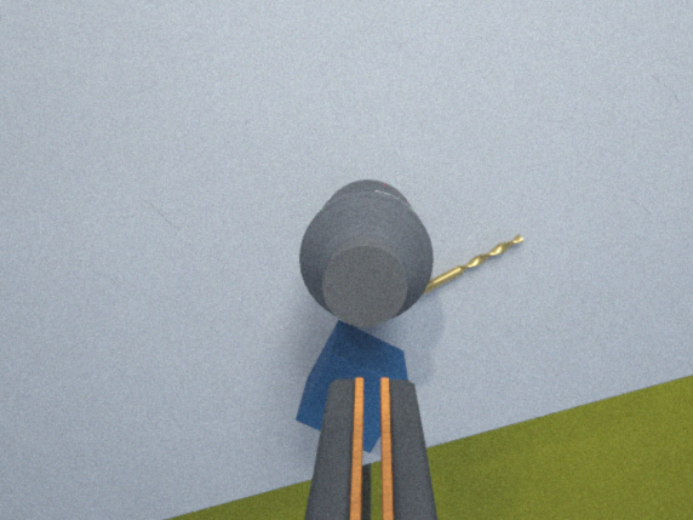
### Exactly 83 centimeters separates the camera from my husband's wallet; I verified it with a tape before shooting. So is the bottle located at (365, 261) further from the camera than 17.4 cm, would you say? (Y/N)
N

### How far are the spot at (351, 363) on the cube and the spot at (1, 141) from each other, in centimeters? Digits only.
24.4

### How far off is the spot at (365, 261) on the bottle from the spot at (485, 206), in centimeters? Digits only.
13.8

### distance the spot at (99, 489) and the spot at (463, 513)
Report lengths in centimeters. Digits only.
122.3

